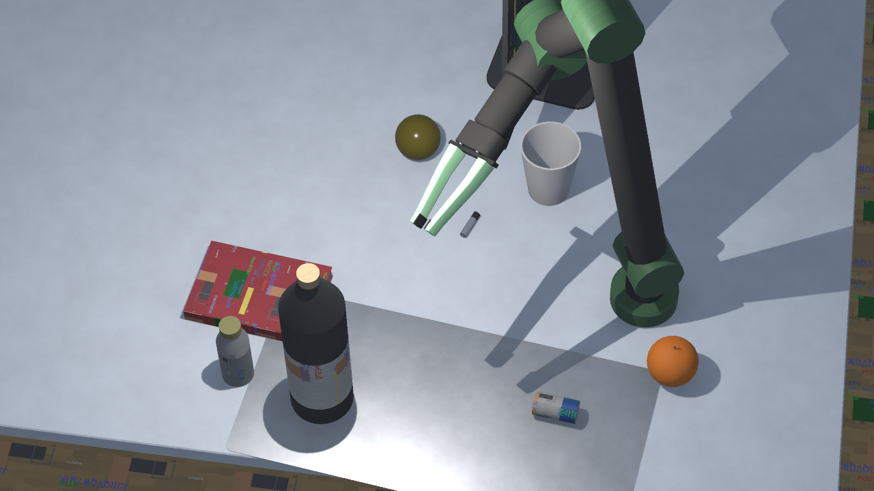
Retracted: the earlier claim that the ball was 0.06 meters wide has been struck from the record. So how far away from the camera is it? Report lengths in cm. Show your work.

Real size ≈ 6.6 cm
Edges: (395, 137), (440, 137)
Size in the image = 440 - 395 = 45 px
Focal length ≈ 2220 px
Depth = focal length · real size / size in the image = 2220 · 6.6 / 45 = 325.6 cm
